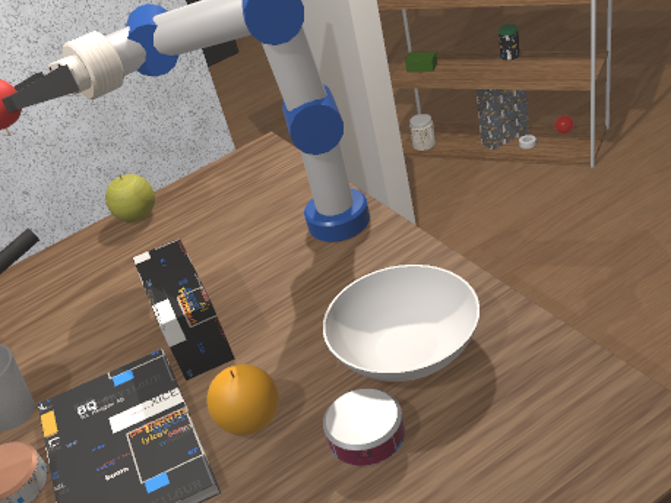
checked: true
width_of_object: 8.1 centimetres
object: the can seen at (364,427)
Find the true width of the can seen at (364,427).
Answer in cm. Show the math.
True span ~ 8.1 cm, as given
So the width is 8.1 cm.
